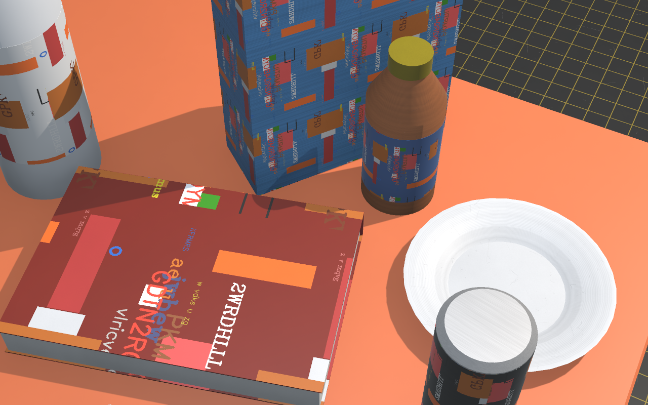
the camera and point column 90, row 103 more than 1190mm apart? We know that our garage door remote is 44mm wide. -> no
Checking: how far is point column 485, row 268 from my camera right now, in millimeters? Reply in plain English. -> Maybe 664mm.
